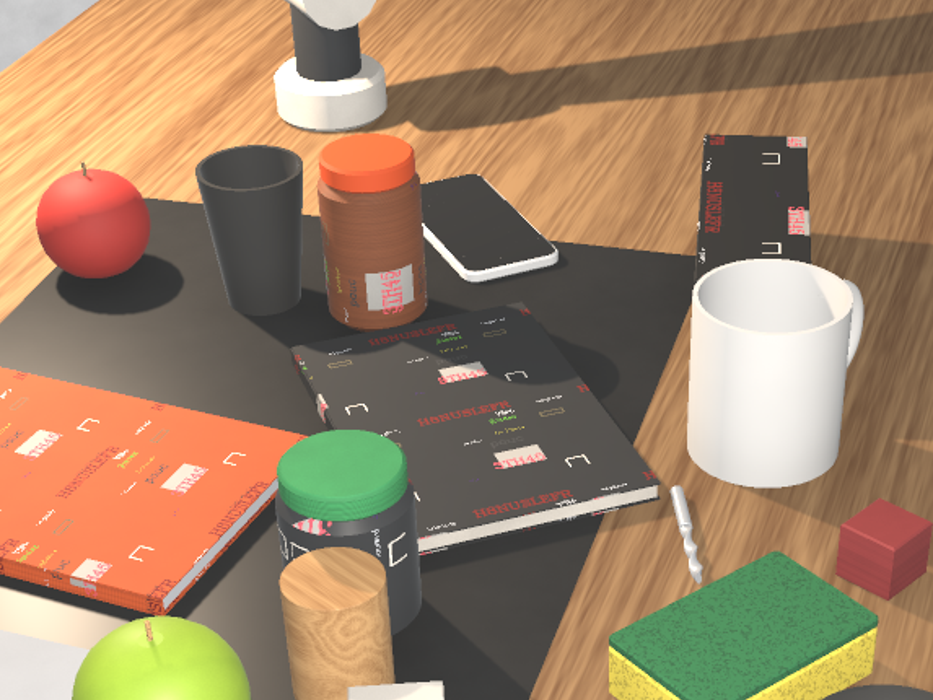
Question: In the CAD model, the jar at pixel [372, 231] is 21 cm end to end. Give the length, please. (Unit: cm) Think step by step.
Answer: Physical size = 21.0 cm (given)
There's nothing to calculate: the length is 21.0 cm.
